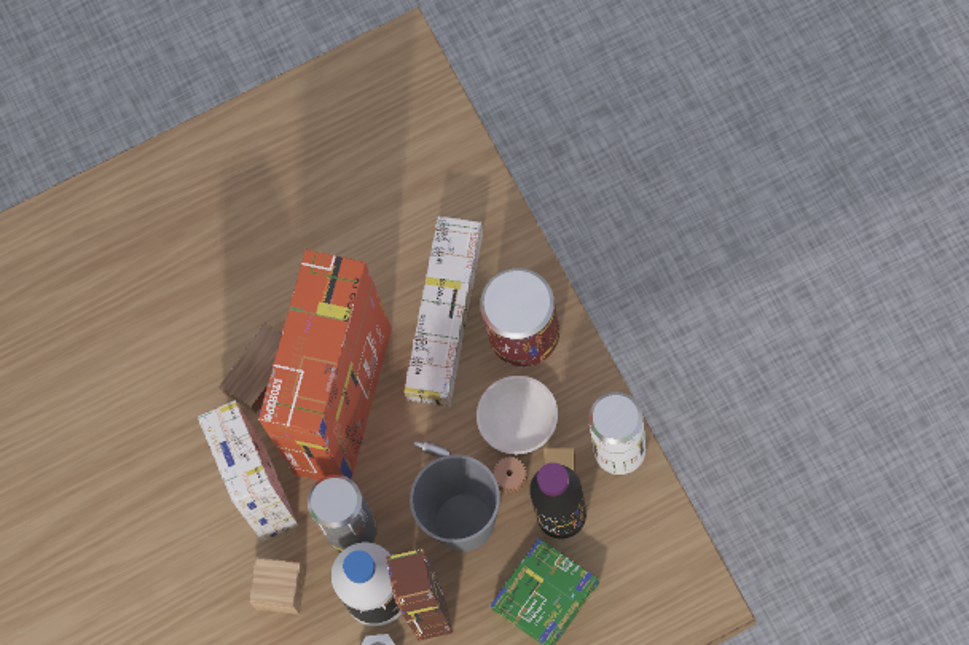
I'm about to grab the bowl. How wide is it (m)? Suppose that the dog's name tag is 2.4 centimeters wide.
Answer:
0.08
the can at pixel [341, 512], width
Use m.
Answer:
0.05
